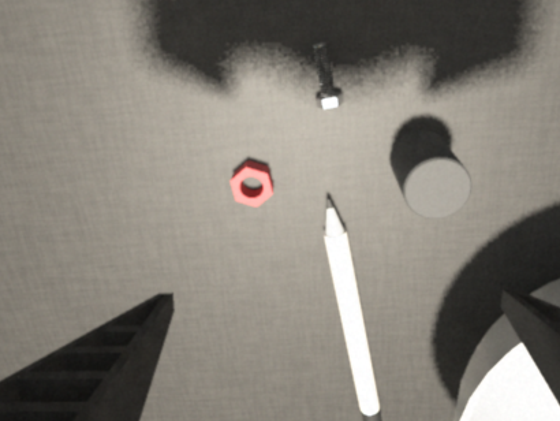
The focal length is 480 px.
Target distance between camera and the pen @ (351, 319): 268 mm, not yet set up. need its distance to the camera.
roughly 229 mm
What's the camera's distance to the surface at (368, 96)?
roughly 190 mm
